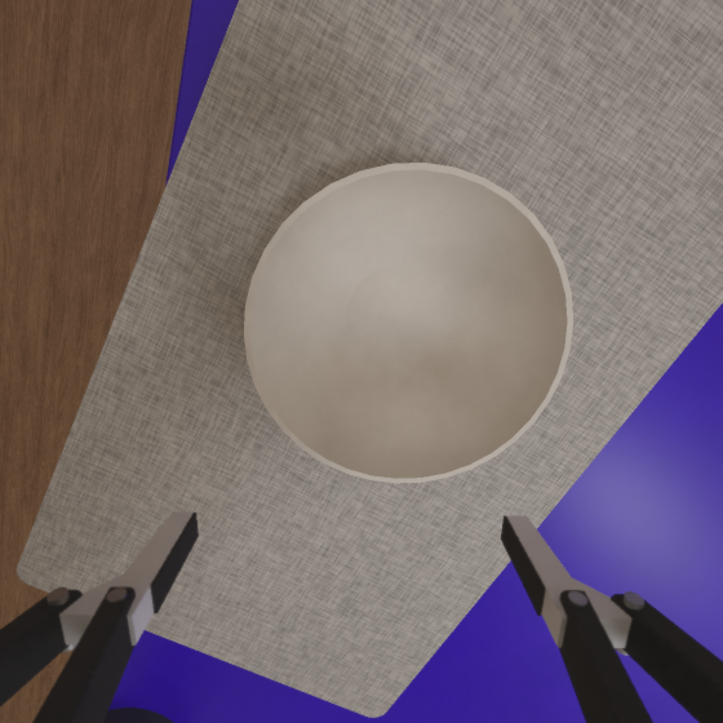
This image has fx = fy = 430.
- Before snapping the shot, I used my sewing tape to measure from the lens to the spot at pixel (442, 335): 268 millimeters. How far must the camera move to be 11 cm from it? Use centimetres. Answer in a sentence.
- That comes to 15.8 cm.
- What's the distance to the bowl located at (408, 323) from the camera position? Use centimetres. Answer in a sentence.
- The camera is 26.6 cm from the bowl located at (408, 323).
